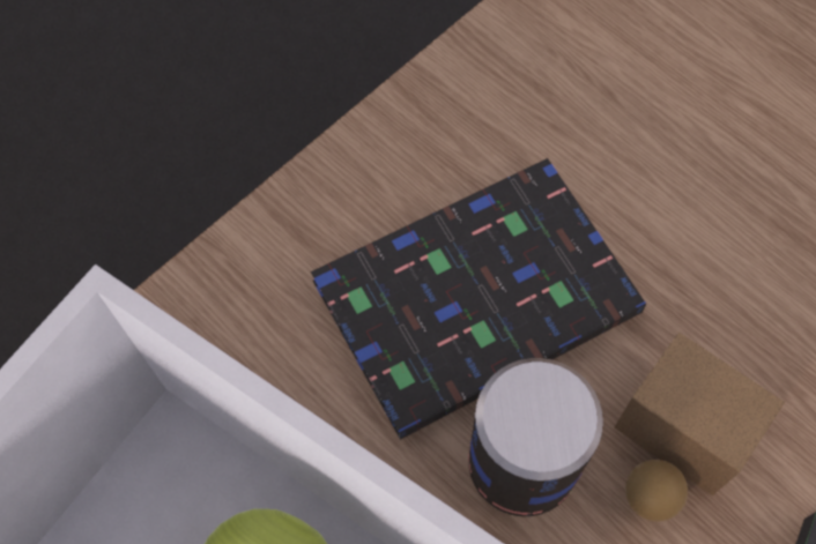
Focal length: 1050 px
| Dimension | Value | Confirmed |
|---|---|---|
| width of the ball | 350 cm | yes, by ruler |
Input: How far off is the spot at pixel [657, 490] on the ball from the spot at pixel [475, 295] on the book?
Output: 18.3 cm
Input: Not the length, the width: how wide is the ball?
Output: That 350 cm doesn't fit this picture. I'd estimate 3.8 cm.
